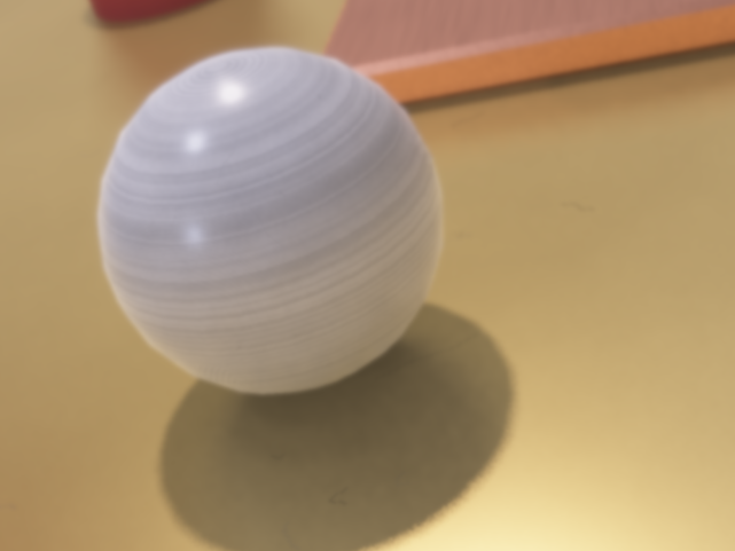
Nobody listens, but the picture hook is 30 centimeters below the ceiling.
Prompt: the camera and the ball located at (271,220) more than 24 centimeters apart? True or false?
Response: False

